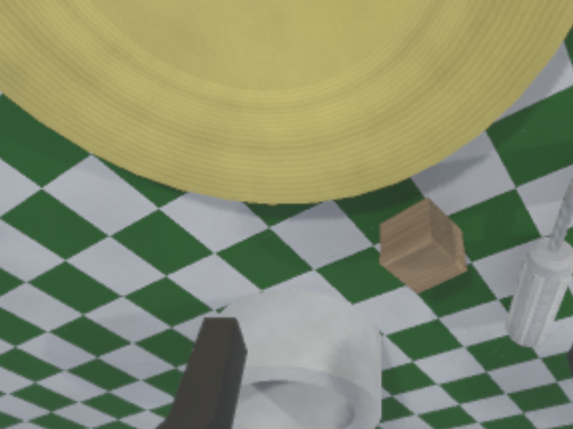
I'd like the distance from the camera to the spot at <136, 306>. ~316 mm
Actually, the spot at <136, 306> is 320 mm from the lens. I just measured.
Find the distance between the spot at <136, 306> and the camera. 320 mm
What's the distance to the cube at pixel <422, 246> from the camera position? ~212 mm
